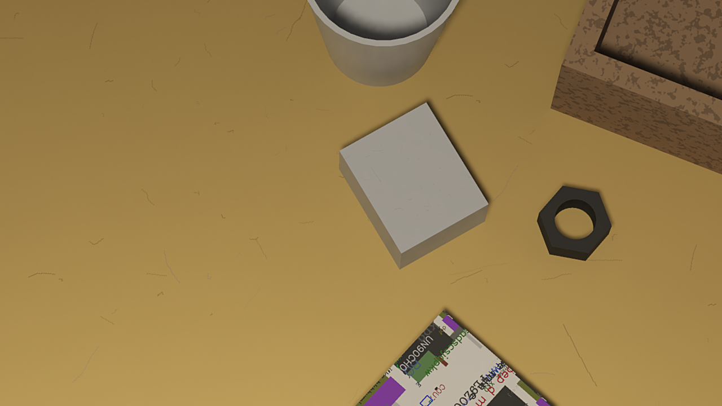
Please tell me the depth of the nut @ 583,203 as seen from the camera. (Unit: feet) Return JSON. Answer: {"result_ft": 4.9}
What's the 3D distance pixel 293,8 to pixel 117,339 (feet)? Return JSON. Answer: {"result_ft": 0.6}
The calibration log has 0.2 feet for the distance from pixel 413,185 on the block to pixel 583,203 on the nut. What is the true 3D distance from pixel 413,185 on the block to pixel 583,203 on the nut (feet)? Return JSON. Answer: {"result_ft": 0.2}
